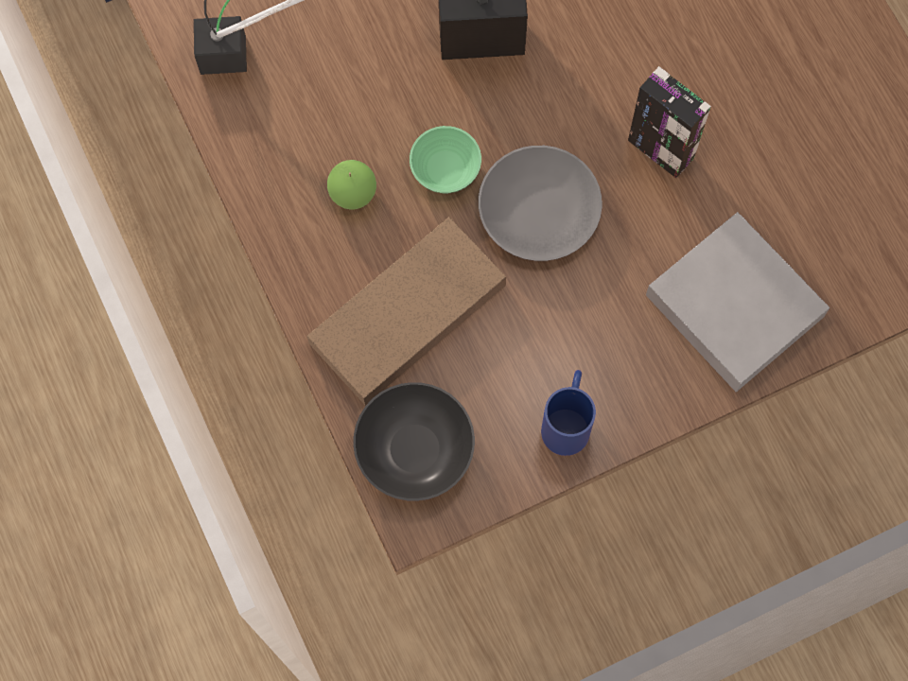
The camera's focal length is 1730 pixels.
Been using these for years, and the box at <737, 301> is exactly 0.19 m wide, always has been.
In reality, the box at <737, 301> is 0.19 m wide.
